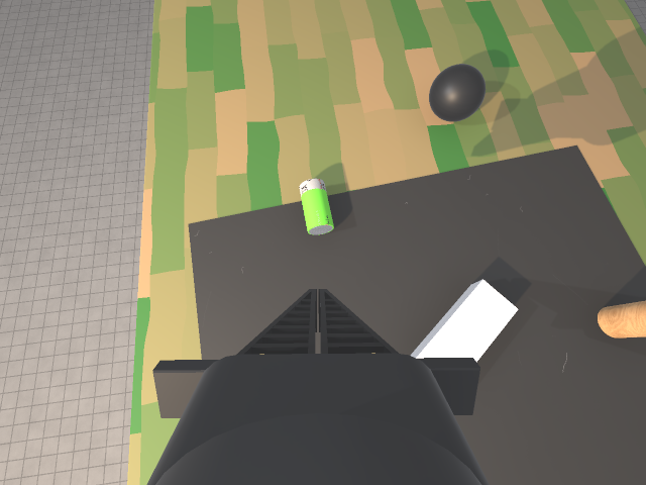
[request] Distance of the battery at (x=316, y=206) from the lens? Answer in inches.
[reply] 12
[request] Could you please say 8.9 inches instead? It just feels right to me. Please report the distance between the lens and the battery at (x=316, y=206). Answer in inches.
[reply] 12
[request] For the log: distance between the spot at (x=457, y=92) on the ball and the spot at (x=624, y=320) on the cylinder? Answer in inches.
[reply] 9.9
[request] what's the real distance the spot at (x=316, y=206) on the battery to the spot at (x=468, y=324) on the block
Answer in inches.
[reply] 6.7
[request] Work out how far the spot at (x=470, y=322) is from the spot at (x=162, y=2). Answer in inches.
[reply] 21.3
